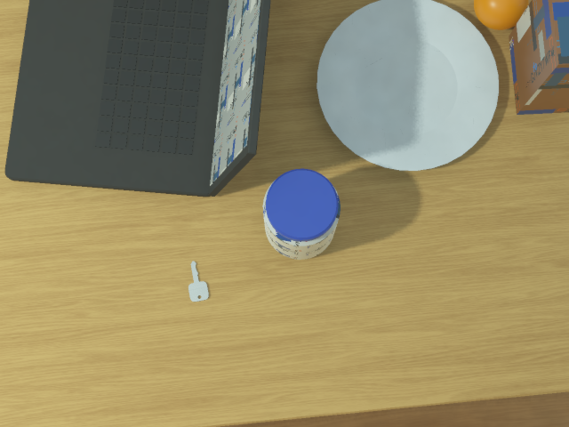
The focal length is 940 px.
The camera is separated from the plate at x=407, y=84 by 110 centimeters.
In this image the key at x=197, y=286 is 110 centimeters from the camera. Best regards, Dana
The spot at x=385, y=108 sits 114 centimeters from the camera.
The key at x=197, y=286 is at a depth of 110 centimeters.
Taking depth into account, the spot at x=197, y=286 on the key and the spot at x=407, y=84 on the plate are 35 centimeters apart.
